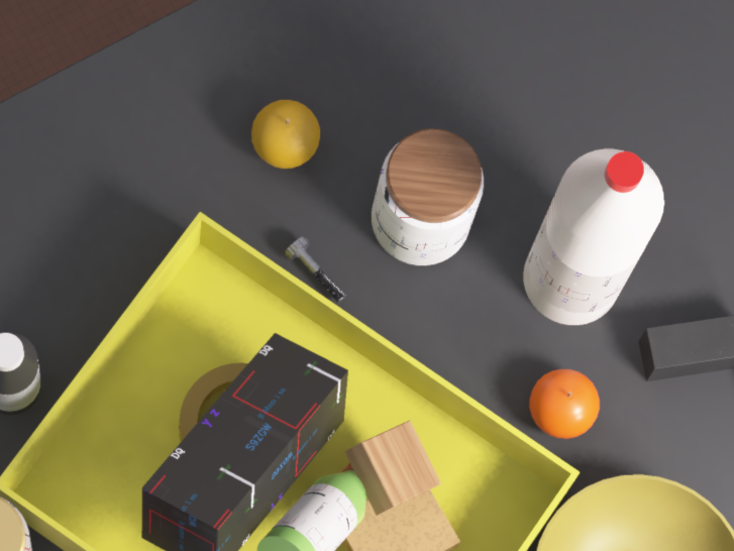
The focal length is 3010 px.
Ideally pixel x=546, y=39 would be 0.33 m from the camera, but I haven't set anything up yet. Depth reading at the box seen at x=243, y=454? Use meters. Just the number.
2.5

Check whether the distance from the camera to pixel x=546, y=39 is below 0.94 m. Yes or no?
No.

